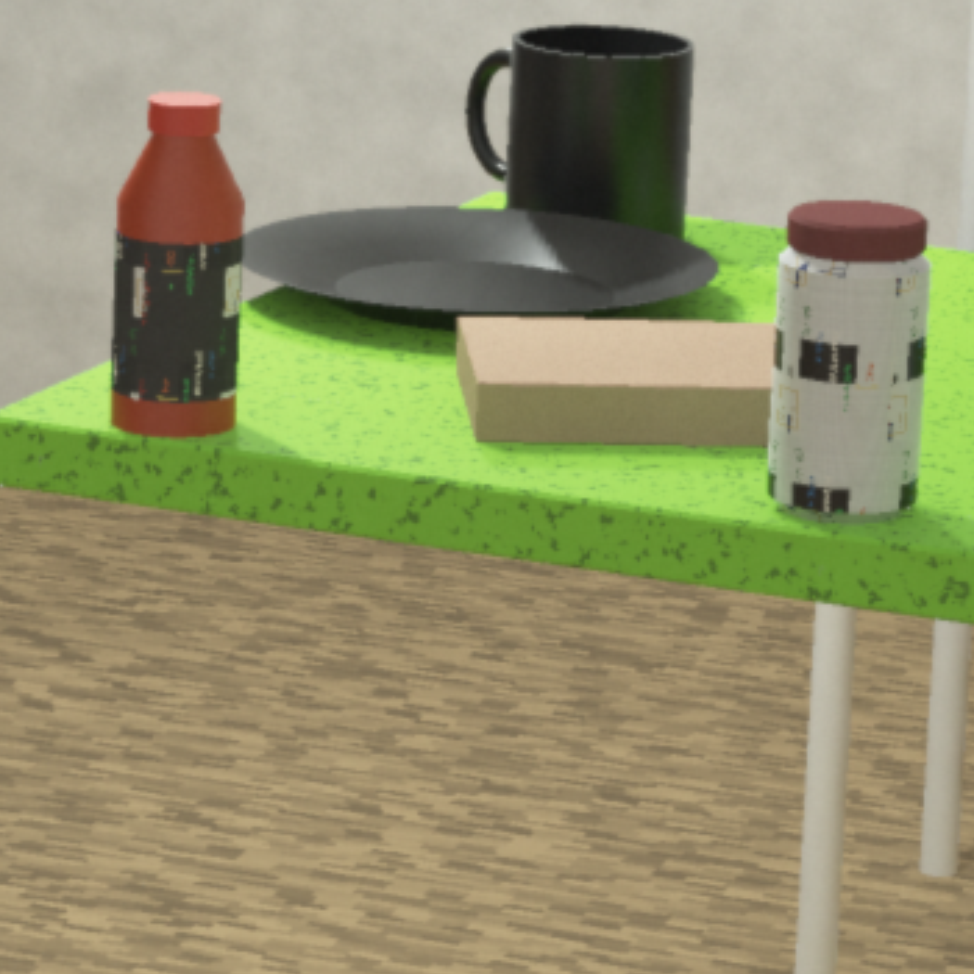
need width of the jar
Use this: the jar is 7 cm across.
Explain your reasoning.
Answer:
Physical span = 7.0 cm (your figure)
No estimate is needed, so the answer is 7.0 cm.
